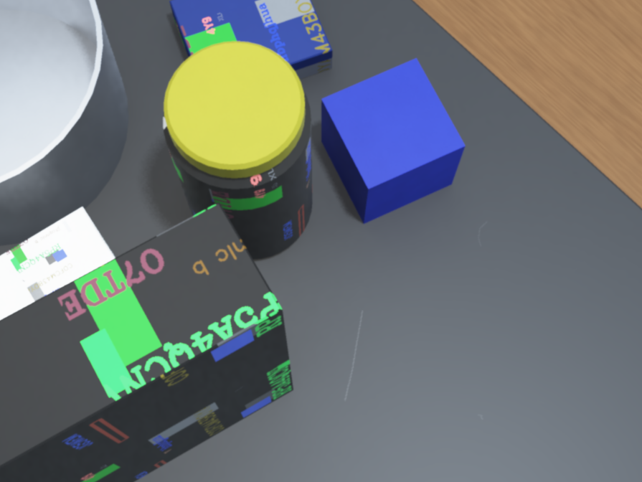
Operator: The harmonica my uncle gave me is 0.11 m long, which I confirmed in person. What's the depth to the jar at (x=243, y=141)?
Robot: 0.486 m
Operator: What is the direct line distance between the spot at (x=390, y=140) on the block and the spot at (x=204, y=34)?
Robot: 0.147 m
